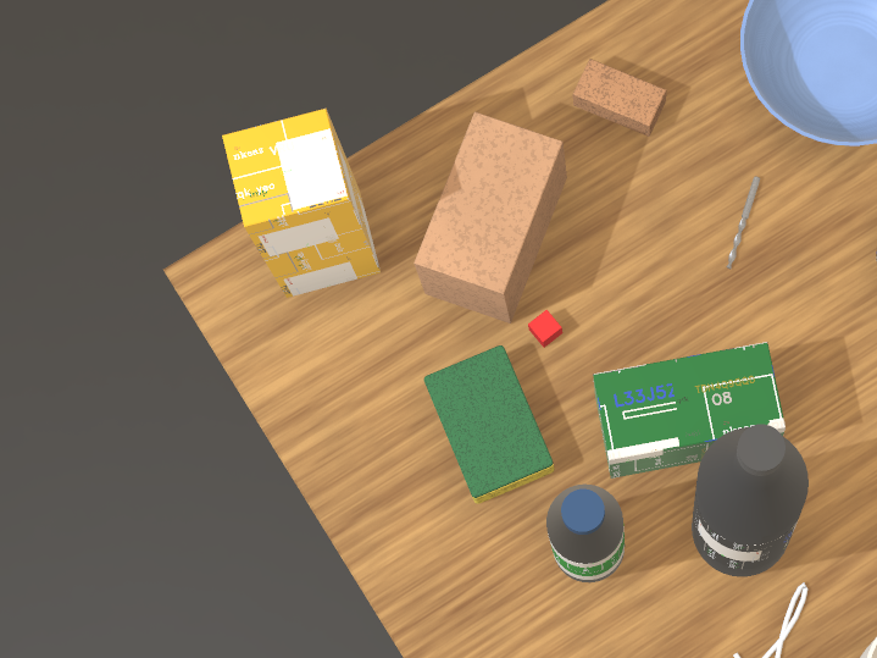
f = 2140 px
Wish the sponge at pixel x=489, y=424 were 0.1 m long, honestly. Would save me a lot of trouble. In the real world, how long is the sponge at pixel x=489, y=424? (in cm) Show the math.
Depth ~ 162.5 cm
Edges: (462, 360), (516, 487)
Span in pixels = sqrt((516 - 462)**2 + (487 - 360)**2) = 138 px
Real span = depth * span in pixels / focal length = 162.5 * 138 / 2140 = 10.5 cm
